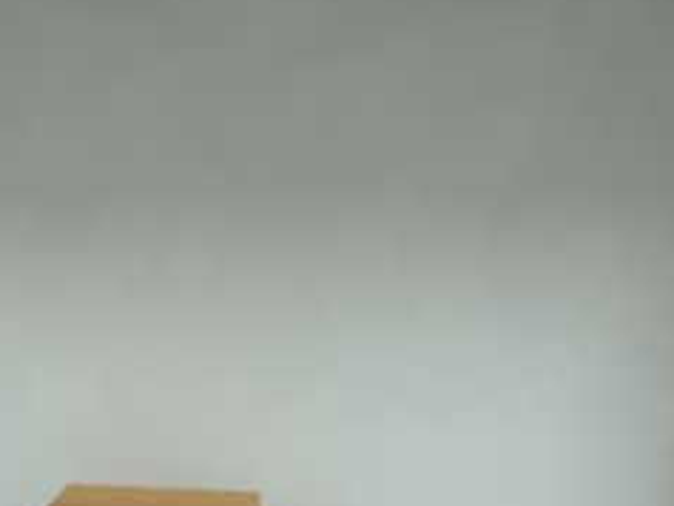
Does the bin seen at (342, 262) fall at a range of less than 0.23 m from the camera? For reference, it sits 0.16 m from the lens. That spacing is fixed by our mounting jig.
Yep
